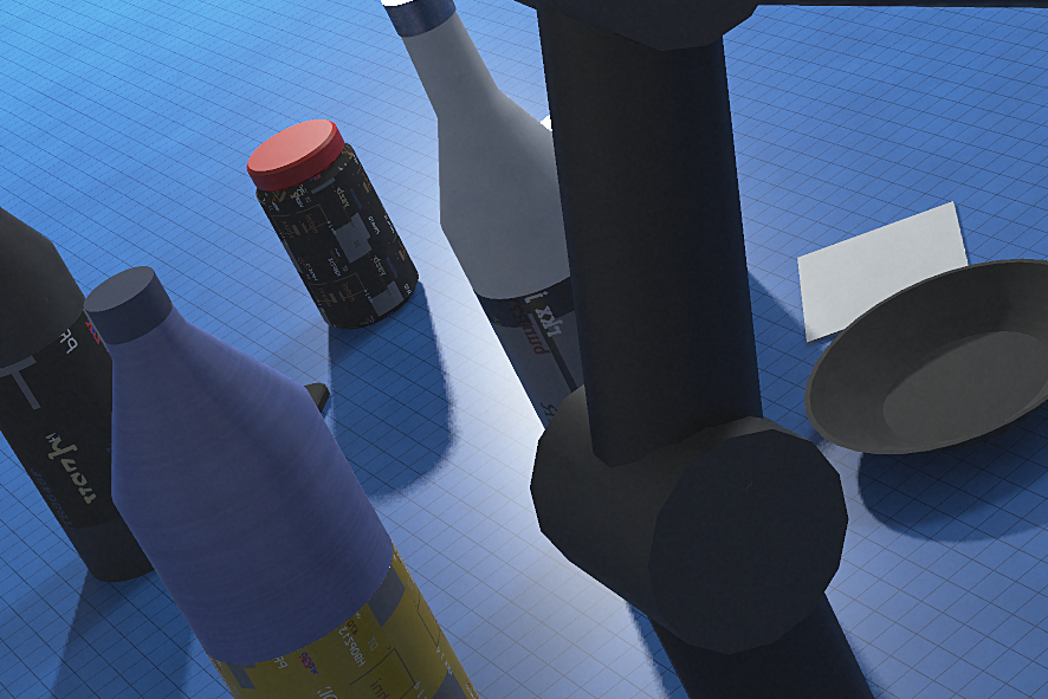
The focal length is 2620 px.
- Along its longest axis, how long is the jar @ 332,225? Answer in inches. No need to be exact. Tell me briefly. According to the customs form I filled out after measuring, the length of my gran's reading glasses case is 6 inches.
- Around 5 inches, longest side.
